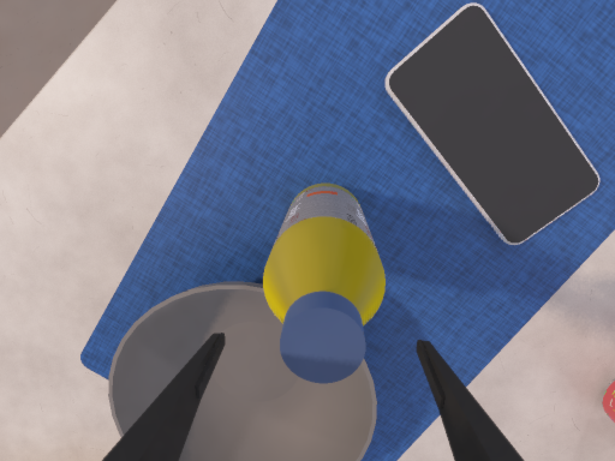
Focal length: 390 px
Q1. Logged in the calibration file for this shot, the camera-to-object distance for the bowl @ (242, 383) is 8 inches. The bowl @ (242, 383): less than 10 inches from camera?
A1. Yes

